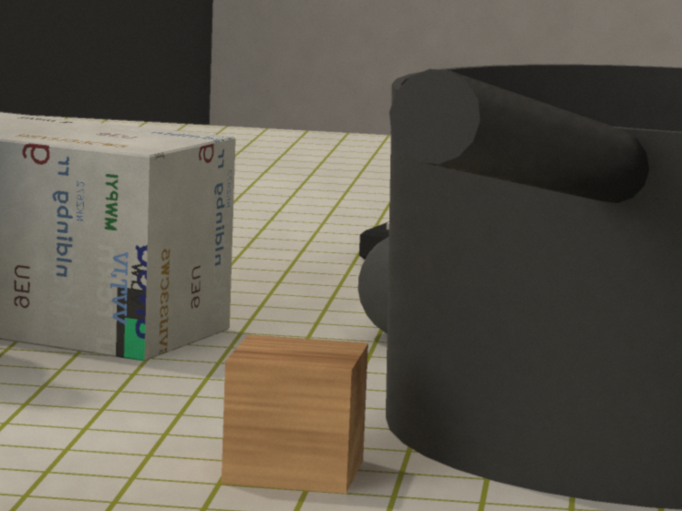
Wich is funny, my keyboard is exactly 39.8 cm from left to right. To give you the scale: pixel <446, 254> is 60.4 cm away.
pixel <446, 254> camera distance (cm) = 60.4
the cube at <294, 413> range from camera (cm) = 58.1
